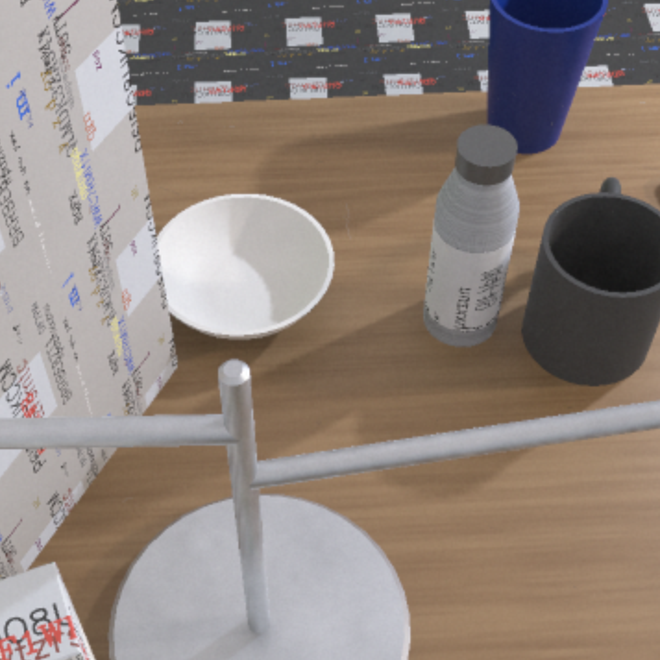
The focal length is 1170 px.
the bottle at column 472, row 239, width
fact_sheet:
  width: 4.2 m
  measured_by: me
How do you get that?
4.2 m can't be right, so I'll go by the picture.
Distance from the camera ~ 62.0 cm
Endpoints: (434, 230), (512, 241)
Span in pixels = sqrt((512 - 434)**2 + (241 - 230)**2) = 79 px
Physical span = distance from the camera * span in pixels / focal length = 62.0 * 79 / 1170 = 4.2 cm
